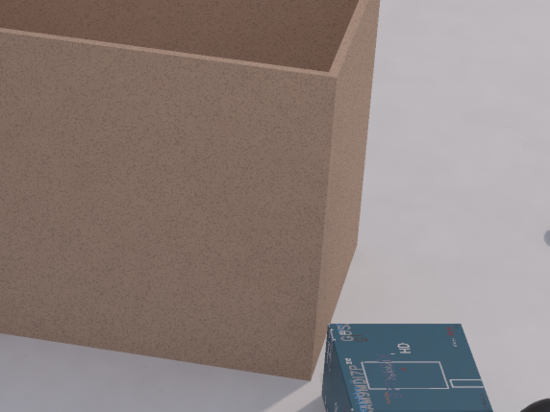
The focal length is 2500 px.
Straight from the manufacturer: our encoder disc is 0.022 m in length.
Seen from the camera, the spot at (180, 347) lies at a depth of 1.66 m.
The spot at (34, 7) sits 1.78 m from the camera.
